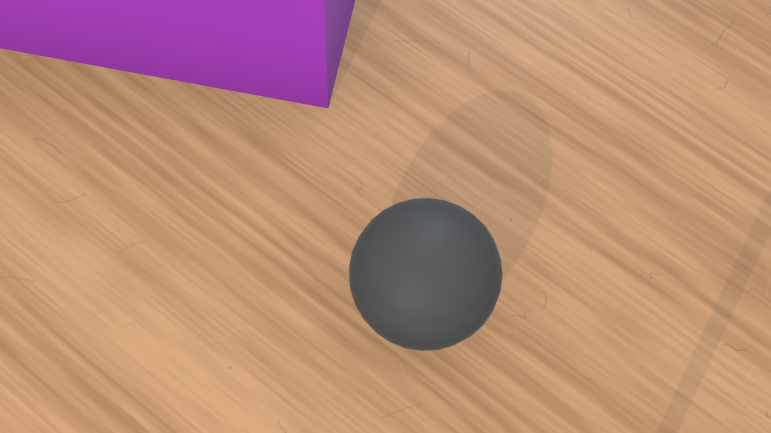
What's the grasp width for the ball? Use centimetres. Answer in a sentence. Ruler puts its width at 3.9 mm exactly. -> Roughly 3.9 cm. The 3.9 mm figure must have the wrong number or unit.
